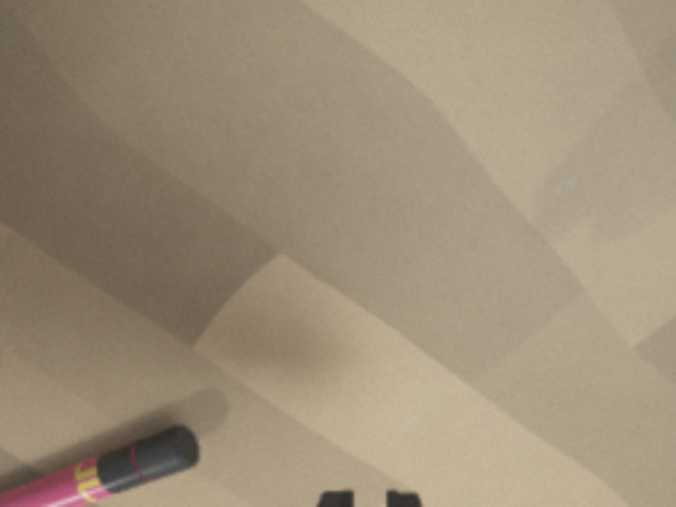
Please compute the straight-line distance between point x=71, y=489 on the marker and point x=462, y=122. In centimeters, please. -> 13.2
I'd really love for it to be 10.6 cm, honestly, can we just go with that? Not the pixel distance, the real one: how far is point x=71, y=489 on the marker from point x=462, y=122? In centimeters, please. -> 13.2
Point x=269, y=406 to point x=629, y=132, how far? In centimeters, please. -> 9.9
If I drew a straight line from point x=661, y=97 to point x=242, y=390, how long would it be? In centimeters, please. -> 10.9
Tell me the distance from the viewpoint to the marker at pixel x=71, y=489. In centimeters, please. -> 15.4
